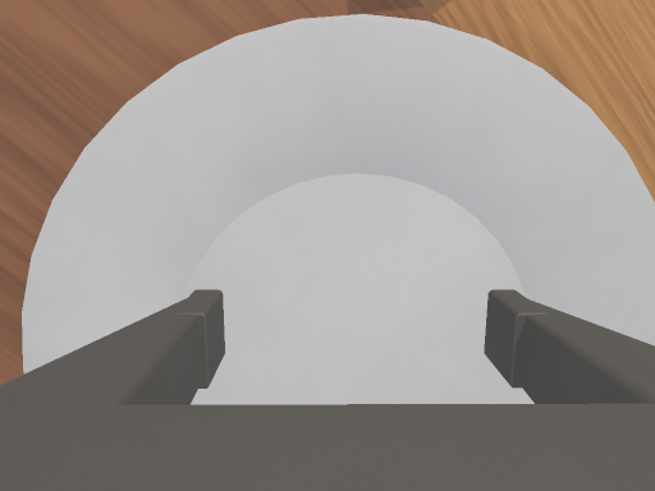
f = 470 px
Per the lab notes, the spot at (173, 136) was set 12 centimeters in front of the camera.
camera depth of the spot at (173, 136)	12 centimeters
